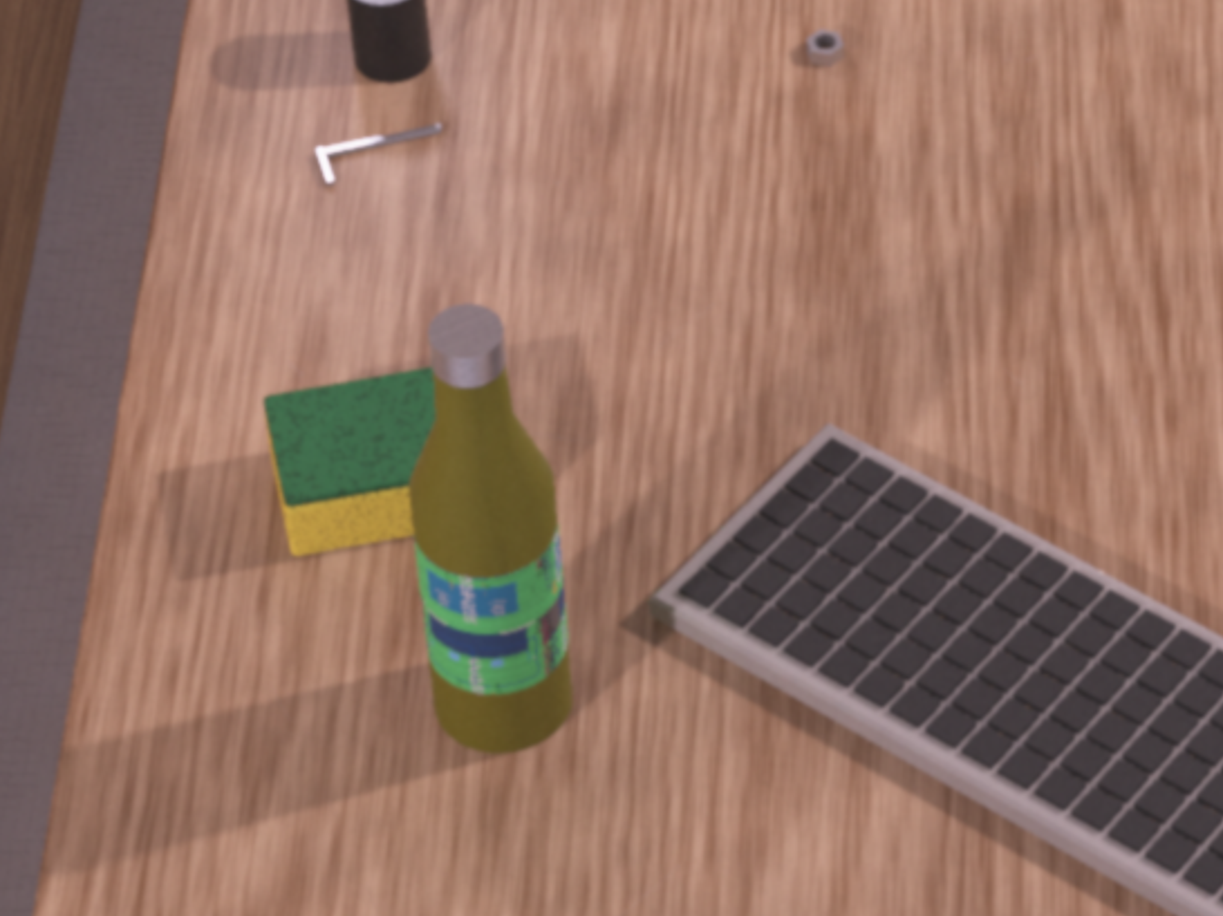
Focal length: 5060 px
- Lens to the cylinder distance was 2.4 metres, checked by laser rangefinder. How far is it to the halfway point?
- 1.2 metres.
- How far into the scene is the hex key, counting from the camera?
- Approx. 2.4 metres.
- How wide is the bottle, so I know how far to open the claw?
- Approx. 0.06 metres.
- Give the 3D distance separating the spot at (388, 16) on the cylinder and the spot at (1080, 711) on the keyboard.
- Approx. 0.52 metres.
